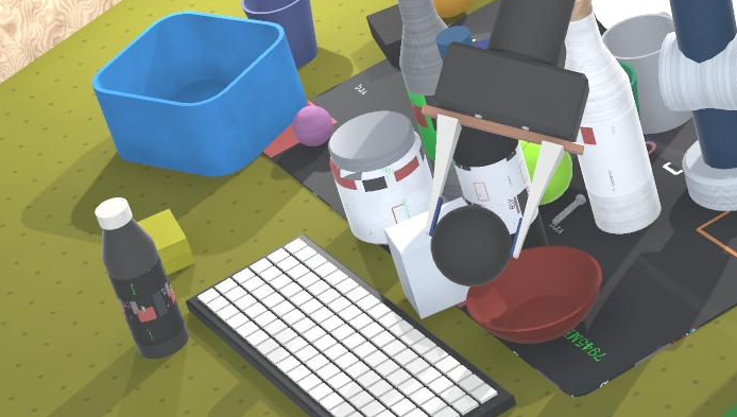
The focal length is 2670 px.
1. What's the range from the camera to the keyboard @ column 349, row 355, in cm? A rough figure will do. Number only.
229
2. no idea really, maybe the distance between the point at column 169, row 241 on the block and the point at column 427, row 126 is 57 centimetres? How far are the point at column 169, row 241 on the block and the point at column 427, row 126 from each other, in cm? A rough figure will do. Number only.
27
